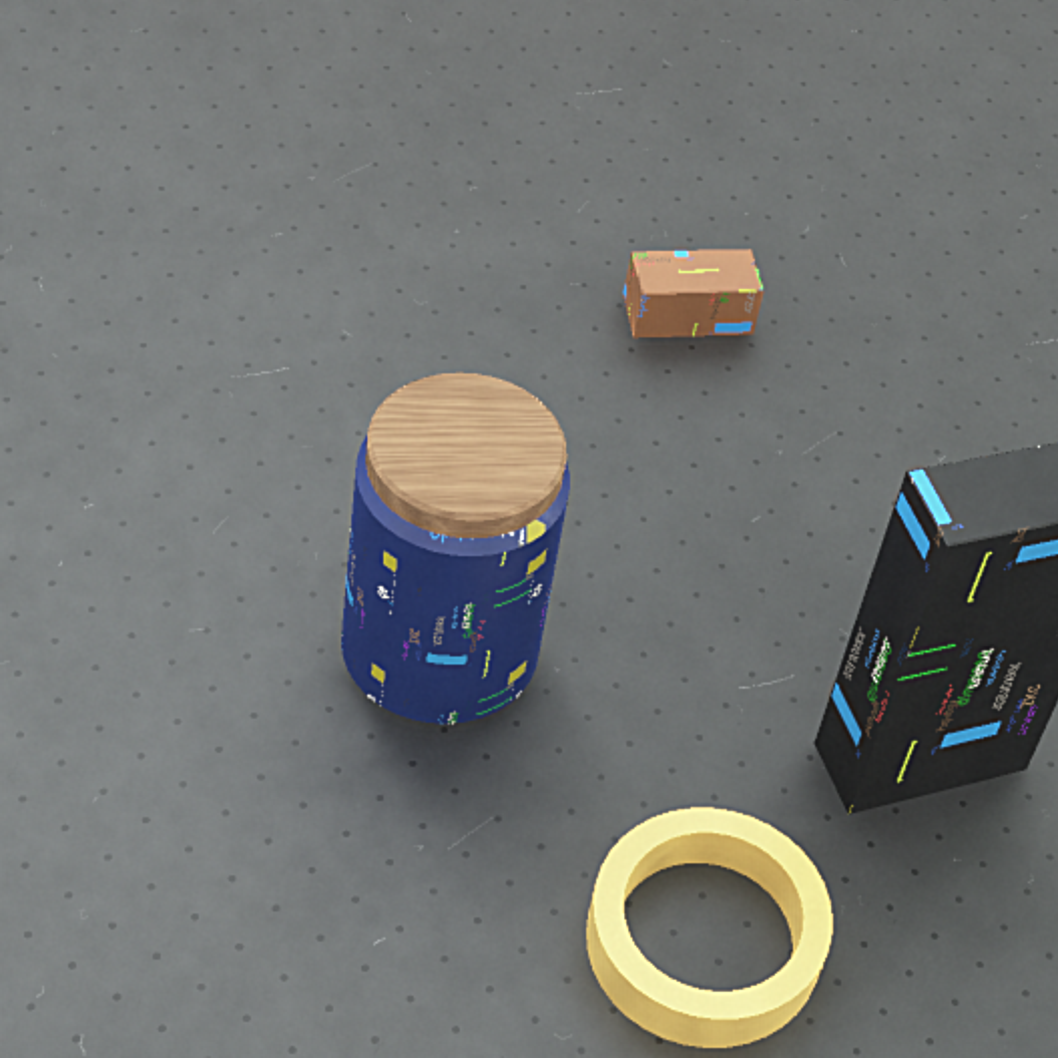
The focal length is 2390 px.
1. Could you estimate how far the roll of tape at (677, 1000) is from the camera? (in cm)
96 centimeters.
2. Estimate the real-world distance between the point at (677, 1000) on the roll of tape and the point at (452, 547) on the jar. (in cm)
20.4 centimeters.
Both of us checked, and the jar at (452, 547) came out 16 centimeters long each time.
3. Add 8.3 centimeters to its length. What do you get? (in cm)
24.3 centimeters.
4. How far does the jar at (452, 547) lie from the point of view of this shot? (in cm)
98.6 centimeters.
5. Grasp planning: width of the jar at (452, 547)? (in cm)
8.7 centimeters.
